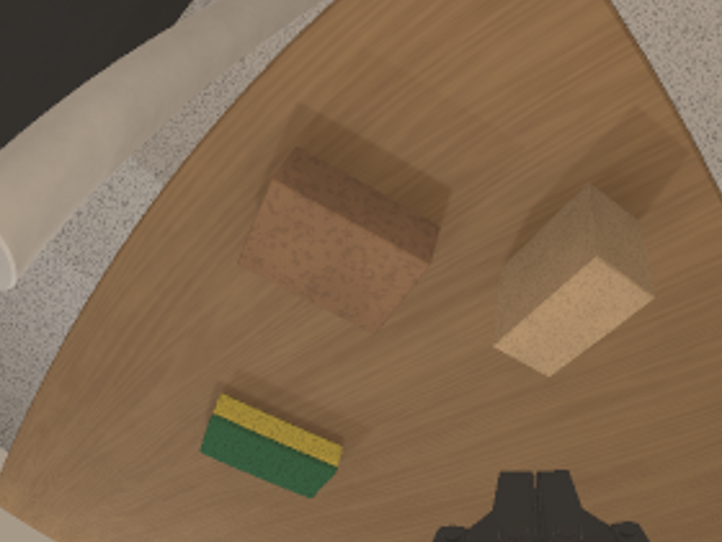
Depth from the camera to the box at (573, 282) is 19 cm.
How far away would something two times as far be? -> 38 cm
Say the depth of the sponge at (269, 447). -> roughly 38.7 cm
